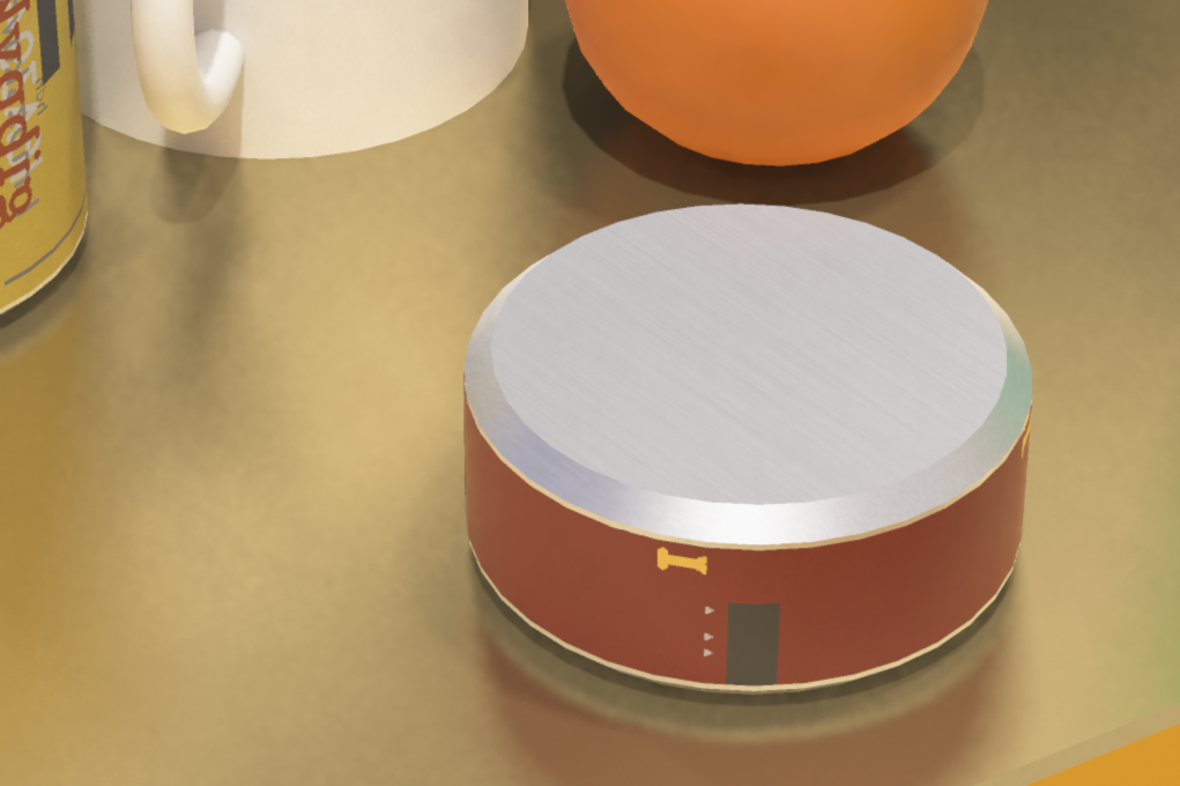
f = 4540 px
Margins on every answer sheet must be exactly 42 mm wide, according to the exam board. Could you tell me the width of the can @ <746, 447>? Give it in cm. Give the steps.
Distance: about 67.0 cm
Opposite edges: (465, 449), (1028, 449)
Apparent span = 1028 - 465 = 563 px
True span = distance * apparent span / focal length = 67.0 * 563 / 4540 = 8.3 cm
